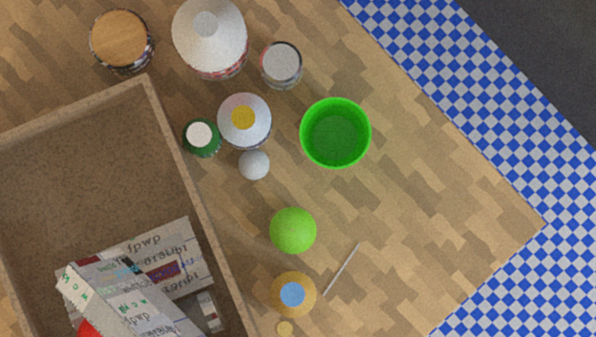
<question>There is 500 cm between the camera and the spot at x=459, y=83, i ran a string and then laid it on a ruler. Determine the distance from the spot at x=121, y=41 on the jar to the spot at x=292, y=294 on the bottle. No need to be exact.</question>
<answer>44 cm</answer>
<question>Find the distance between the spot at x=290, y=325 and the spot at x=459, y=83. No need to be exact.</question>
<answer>I get 106 cm.</answer>
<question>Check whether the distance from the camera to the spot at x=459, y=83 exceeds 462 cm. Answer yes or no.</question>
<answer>yes</answer>
